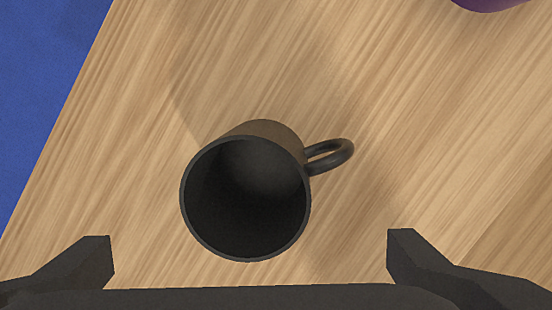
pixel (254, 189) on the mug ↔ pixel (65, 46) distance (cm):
85.8
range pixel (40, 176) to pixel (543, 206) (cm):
46.4
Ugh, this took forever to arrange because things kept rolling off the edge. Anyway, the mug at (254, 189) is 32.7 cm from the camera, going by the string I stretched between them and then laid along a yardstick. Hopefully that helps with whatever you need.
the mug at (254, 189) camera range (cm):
32.7
